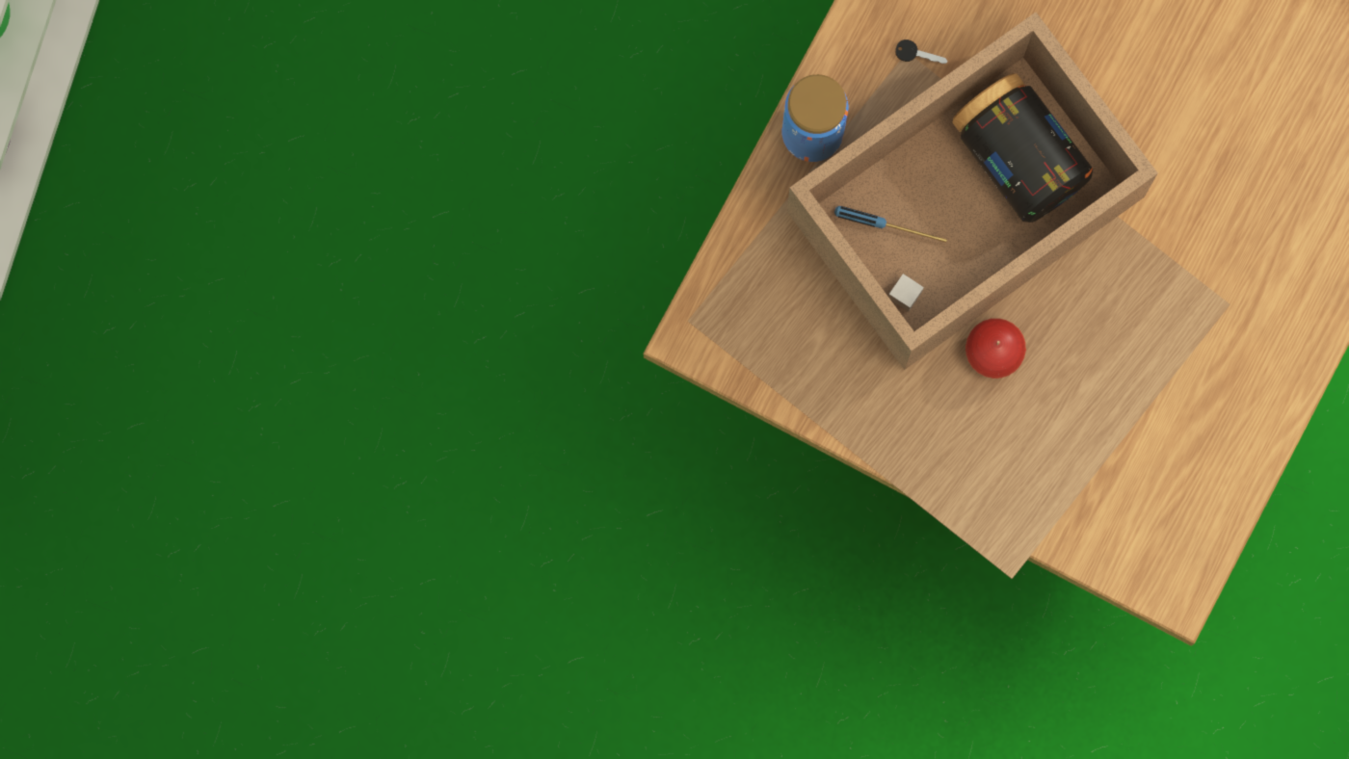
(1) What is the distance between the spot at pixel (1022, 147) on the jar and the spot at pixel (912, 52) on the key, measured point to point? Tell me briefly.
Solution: The distance is about 0.18 meters.
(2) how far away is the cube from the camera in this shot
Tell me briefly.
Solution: I'd say 4.24 meters.
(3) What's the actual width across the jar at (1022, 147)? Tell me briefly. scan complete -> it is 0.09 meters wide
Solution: 0.09 meters
